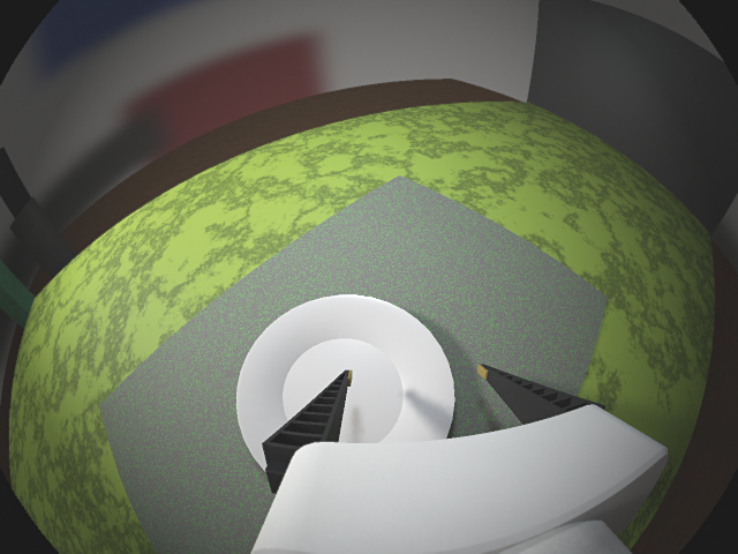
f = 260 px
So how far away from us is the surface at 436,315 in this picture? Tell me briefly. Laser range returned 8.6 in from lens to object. Depth: 8.6 in.
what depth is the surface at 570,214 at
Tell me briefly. 11.8 in.
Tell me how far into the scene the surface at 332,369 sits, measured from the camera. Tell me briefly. 7.5 in.
